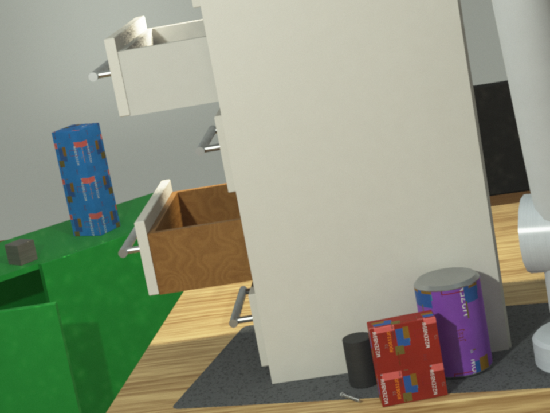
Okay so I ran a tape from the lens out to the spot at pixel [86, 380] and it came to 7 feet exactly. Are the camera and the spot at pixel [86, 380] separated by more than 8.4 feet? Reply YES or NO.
NO
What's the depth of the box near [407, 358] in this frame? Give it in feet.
It's 3.9 feet away.
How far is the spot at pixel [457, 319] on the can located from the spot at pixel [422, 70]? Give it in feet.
It comes to 0.7 feet.
